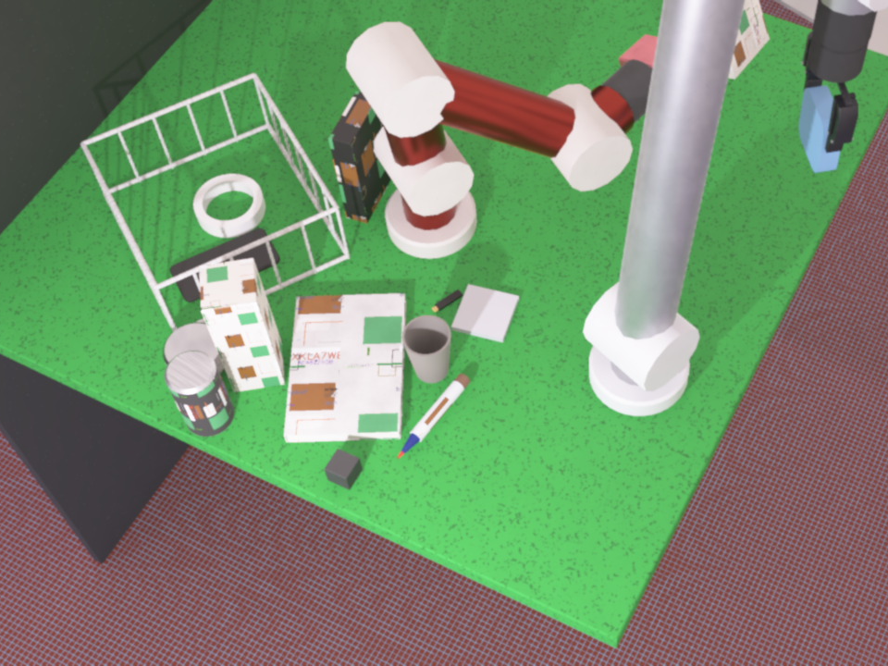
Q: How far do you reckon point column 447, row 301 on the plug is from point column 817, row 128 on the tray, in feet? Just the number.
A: 1.9
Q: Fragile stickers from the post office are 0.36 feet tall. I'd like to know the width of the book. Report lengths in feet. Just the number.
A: 0.5
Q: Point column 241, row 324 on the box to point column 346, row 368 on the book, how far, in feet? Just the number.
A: 0.6
